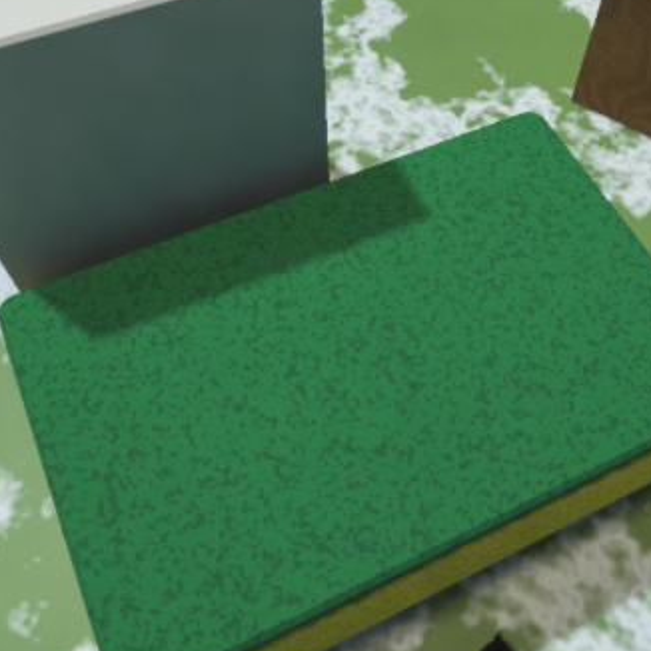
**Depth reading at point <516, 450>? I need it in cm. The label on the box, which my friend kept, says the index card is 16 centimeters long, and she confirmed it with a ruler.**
13.8 centimeters

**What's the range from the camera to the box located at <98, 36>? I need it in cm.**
12.7 centimeters

